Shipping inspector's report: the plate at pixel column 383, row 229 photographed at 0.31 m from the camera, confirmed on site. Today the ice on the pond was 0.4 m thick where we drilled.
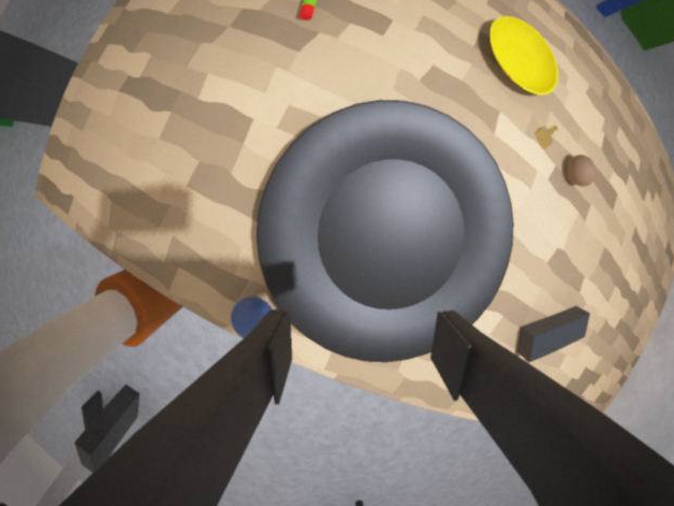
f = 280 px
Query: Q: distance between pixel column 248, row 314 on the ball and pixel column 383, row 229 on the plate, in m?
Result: 0.18 m
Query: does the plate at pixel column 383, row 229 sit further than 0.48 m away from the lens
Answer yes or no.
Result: no
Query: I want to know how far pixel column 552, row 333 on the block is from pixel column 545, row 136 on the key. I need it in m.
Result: 0.29 m
